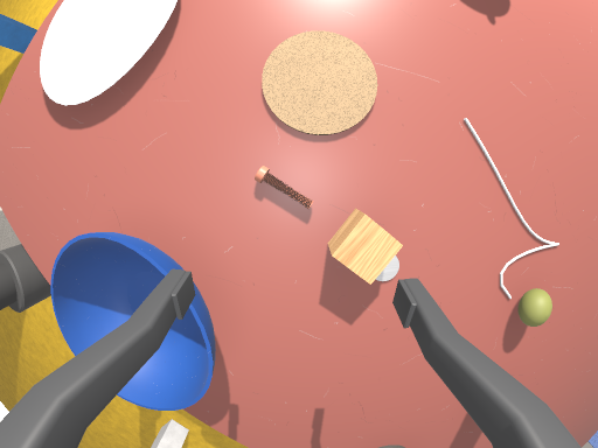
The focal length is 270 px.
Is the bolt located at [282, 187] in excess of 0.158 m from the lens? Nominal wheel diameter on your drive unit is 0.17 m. yes
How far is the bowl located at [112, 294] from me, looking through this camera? 0.211 m
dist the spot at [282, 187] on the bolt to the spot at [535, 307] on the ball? 0.262 m
